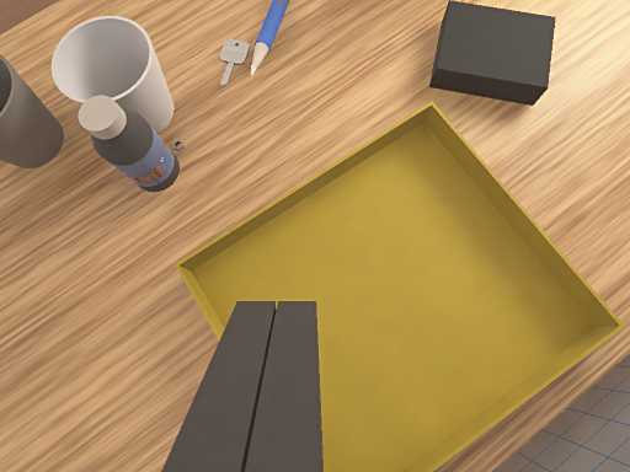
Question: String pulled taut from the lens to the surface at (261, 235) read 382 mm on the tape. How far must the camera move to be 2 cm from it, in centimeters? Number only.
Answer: 36.2

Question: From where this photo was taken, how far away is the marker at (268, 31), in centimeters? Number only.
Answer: 42.3

